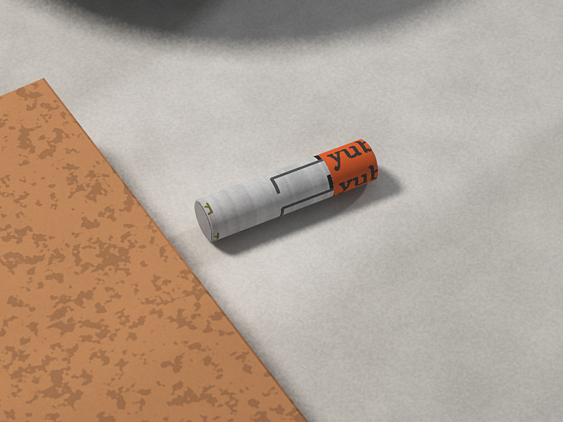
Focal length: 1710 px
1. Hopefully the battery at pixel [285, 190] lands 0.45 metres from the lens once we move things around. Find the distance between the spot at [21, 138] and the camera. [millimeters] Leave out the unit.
394
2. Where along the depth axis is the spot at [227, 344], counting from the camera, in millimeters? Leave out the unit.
355
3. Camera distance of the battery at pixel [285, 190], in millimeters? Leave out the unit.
399
